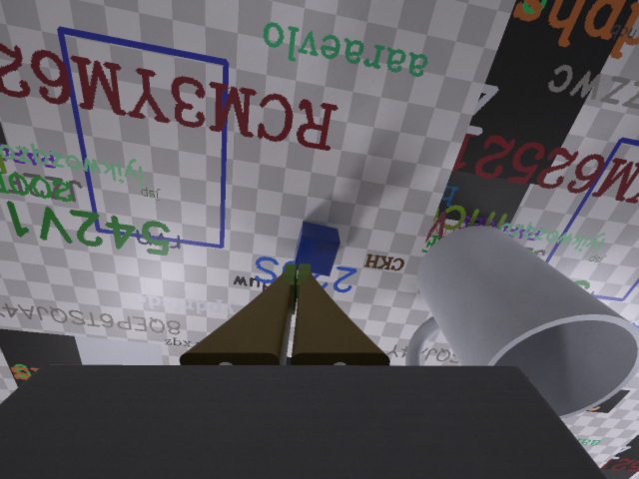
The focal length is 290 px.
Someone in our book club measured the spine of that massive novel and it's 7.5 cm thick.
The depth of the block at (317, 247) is 16.6 cm.
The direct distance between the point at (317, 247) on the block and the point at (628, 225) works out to 20.7 cm.
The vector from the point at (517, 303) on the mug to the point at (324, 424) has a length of 10.5 cm.
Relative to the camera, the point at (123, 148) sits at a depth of 16 cm.
